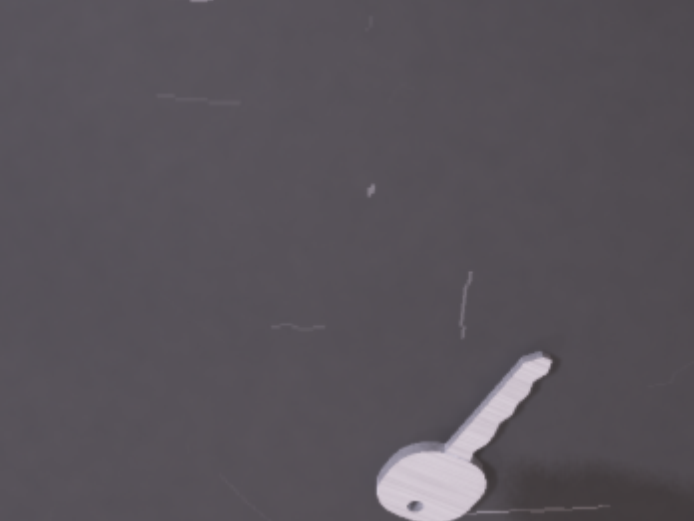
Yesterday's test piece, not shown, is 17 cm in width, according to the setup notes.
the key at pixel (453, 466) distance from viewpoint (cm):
17.1
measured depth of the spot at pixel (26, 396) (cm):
16.2
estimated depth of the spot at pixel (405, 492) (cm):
17.5
